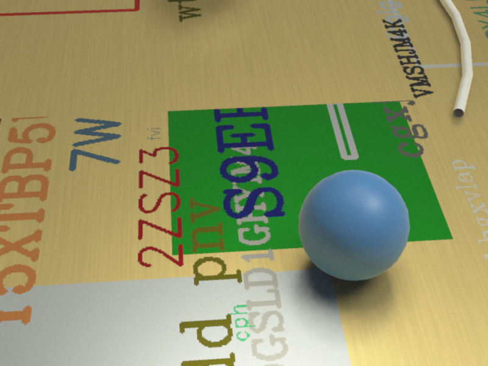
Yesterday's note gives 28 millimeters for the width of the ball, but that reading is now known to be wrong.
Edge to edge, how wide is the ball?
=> approx. 41 millimeters
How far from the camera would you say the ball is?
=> approx. 291 millimeters
